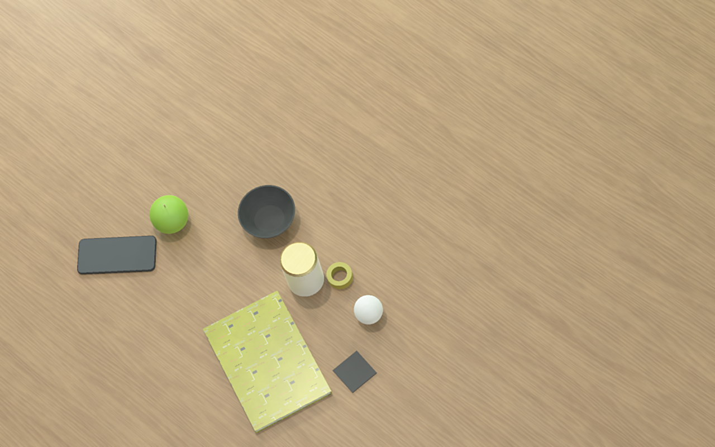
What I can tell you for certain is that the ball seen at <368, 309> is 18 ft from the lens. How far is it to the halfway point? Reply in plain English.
That comes to 9 ft.
